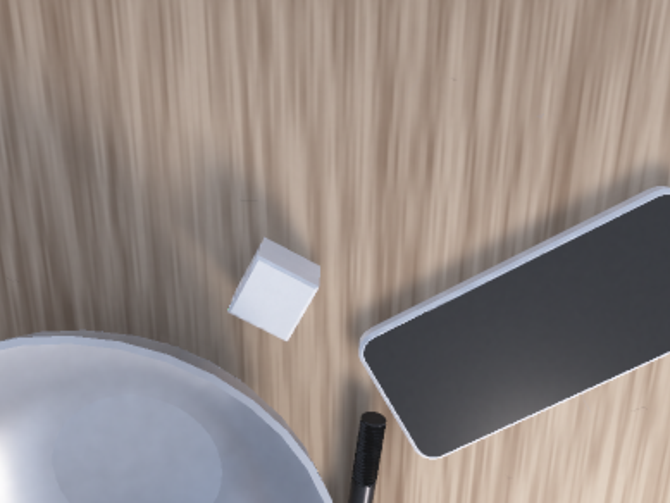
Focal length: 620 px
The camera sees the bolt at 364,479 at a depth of 11.1 inches.
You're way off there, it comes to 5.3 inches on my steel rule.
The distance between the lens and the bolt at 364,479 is 5.3 inches.
